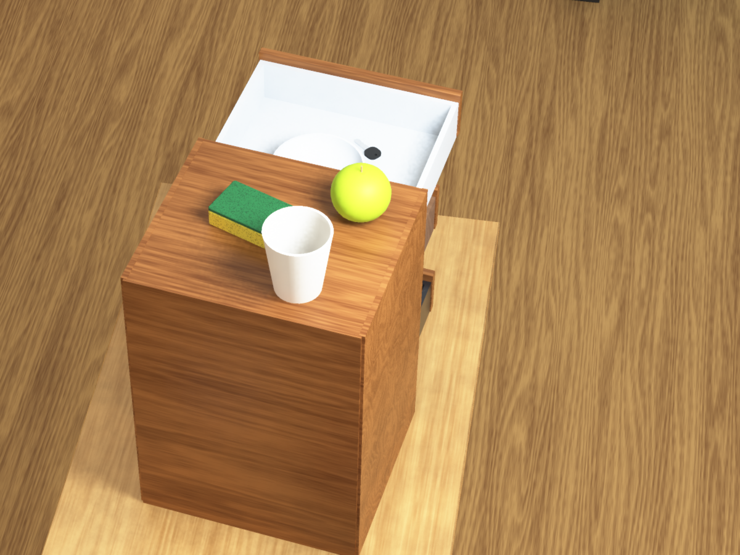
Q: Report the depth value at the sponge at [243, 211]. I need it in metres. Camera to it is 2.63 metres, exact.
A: 2.63 metres.
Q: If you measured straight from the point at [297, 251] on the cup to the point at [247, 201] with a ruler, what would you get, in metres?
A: Approx. 0.11 metres.
